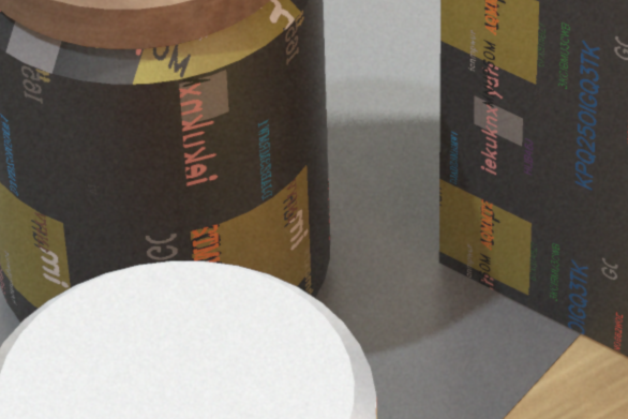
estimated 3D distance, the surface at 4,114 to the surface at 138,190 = 3.3cm
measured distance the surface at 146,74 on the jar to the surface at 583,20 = 9.3cm
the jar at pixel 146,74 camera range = 65.6cm
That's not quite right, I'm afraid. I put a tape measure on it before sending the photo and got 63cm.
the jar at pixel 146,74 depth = 63cm
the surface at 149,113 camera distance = 63.6cm
